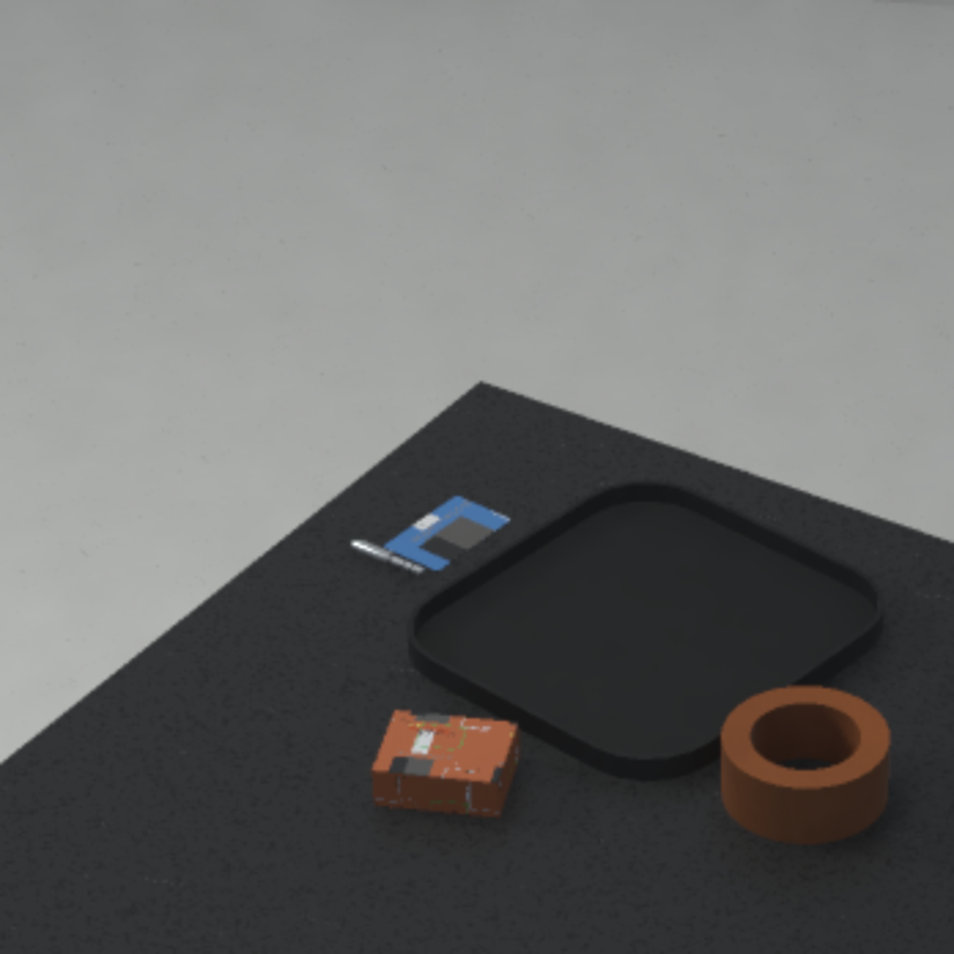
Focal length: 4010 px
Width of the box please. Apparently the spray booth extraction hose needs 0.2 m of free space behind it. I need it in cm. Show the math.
Depth ~ 273.8 cm
Endpoints: (377, 757), (514, 770)
Span in the image = sqrt((514 - 377)**2 + (770 - 757)**2) = 138 px
True span = depth * span in the image / focal length = 273.8 * 138 / 4010 = 9.4 cm
